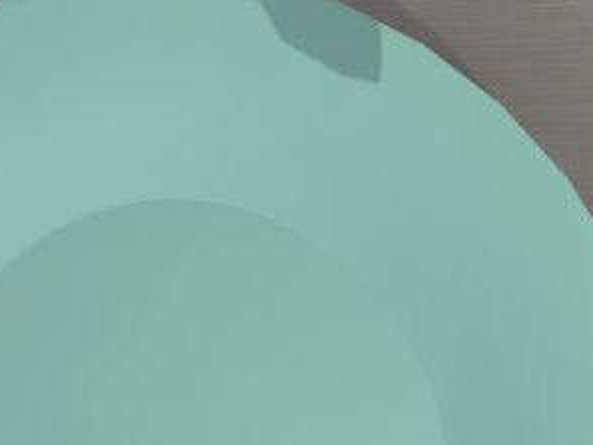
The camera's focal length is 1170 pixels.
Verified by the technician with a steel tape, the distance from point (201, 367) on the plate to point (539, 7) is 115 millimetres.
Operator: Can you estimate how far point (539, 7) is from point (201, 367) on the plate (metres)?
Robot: 0.115 metres
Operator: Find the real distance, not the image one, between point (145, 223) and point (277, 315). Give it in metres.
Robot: Around 0.04 metres
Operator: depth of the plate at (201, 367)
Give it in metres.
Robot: Around 0.279 metres
